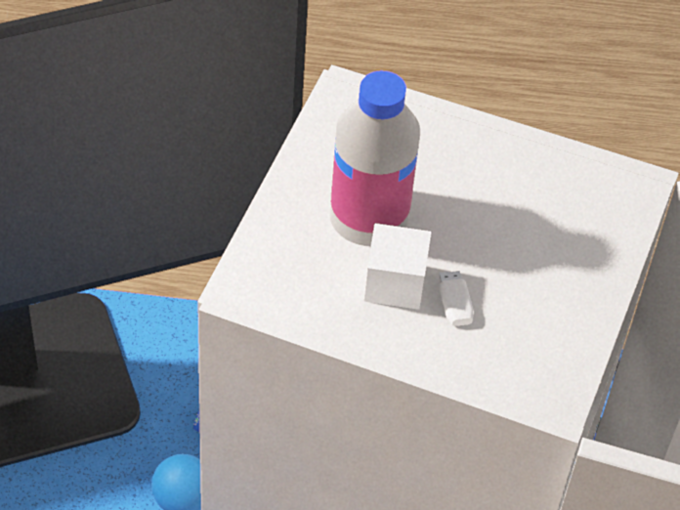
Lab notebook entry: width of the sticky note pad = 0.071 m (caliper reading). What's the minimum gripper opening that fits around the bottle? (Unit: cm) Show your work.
Depth ≈ 118.5 cm
Endpoints: (334, 155), (416, 162)
Size in pixels = √((416 - 334)² + (162 - 155)²) = 82 px
Focal length ≈ 1810 px
Physical size = depth × size in pixels / focal length = 118.5 × 82 / 1810 = 5.4 cm
